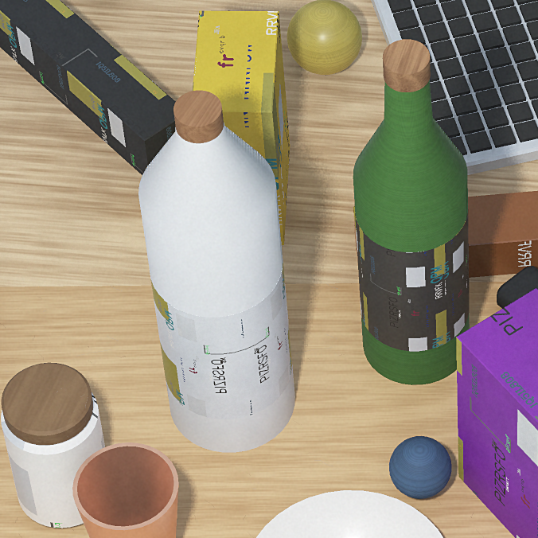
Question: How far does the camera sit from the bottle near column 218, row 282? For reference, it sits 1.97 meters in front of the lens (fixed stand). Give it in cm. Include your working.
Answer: Distance ≈ 197.0 cm (as stated)
No estimate is needed, so the answer is 197.0 cm.
